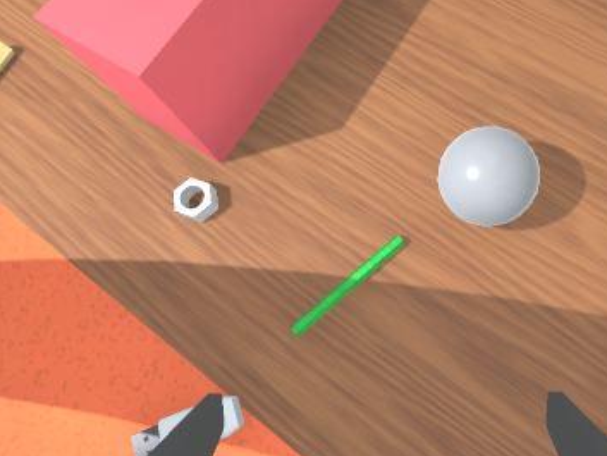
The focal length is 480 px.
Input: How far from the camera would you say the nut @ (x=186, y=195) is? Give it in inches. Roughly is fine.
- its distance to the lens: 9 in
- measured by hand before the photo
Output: 9
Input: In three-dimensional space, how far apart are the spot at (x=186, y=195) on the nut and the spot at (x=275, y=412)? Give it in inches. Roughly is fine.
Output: 4
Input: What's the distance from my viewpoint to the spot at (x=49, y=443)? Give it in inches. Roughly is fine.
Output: 9
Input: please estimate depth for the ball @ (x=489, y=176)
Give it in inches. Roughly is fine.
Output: 7
